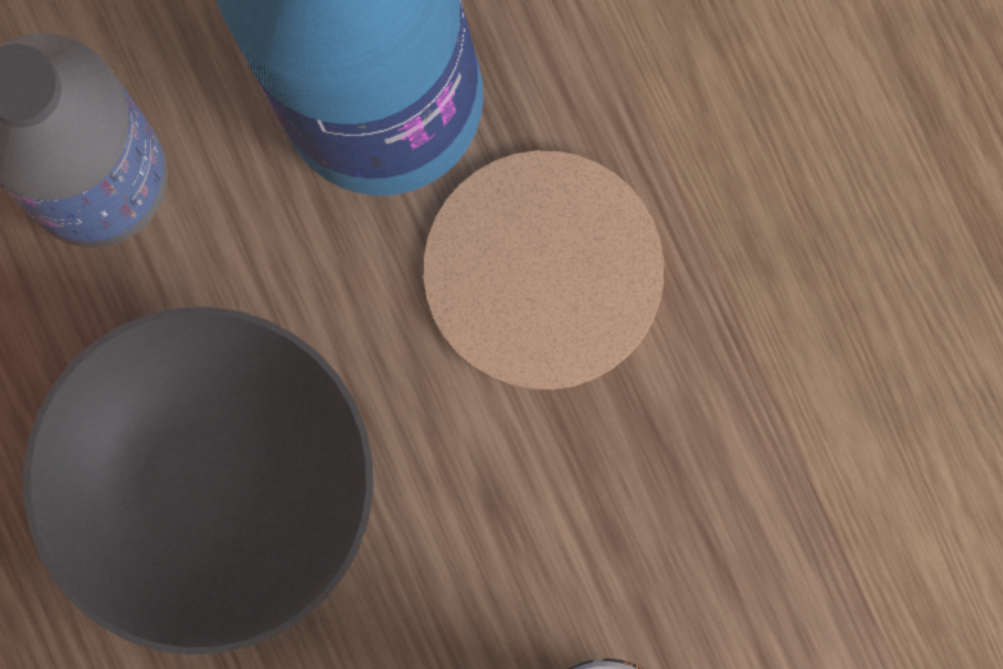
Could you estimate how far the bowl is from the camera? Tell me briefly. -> Its depth is about 1.7 m.
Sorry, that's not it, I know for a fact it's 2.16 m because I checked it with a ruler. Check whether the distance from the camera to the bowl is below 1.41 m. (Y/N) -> N
